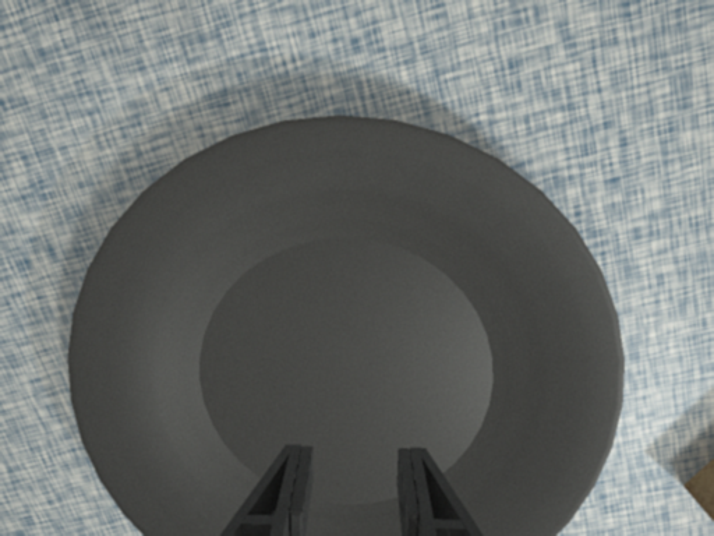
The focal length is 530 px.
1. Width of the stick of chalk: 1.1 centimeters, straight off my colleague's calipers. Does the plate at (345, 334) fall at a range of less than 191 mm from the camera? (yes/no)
no
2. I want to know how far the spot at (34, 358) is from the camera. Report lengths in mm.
253 mm
